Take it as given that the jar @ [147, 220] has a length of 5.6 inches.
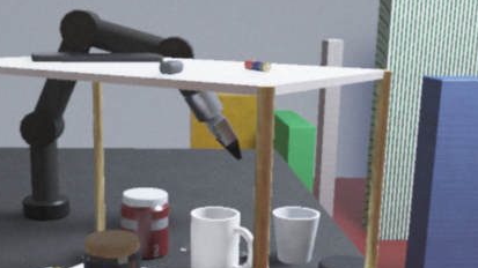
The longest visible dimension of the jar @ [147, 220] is 5.6 inches.
